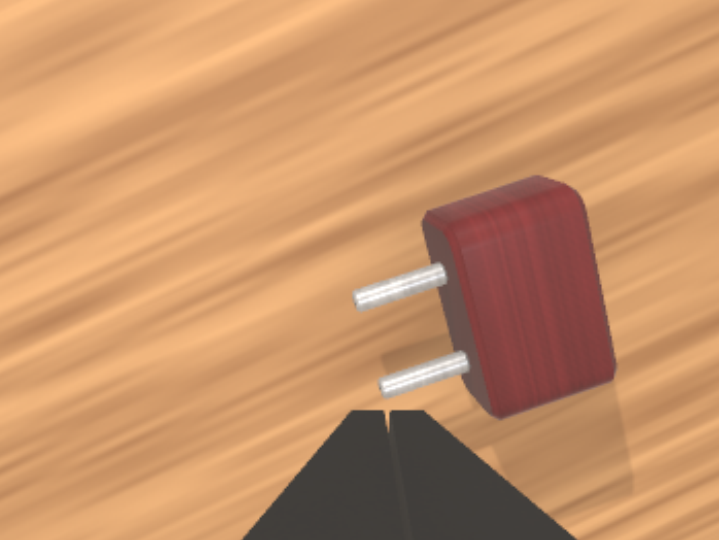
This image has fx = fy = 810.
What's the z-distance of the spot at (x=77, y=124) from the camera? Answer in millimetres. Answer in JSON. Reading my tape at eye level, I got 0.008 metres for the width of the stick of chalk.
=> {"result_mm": 148}
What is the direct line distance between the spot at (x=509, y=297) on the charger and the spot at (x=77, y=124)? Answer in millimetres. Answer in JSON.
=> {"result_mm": 86}
